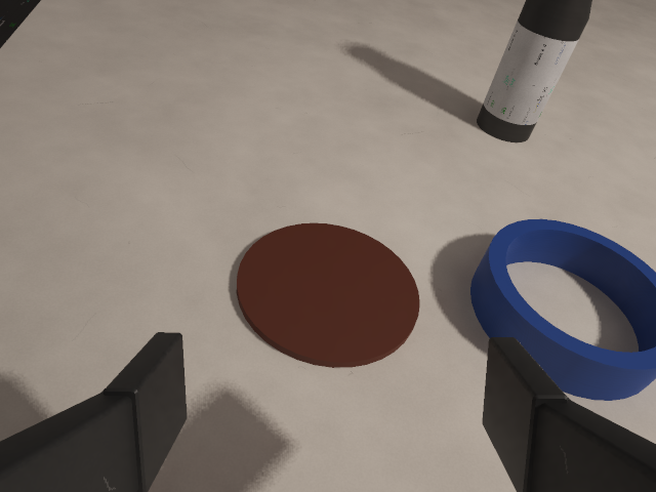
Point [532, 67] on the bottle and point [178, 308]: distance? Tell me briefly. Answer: Roughly 27.9 cm.
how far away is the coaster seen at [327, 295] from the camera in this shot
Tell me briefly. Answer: Close to 22.9 cm.
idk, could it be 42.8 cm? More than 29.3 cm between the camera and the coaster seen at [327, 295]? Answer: Nope.
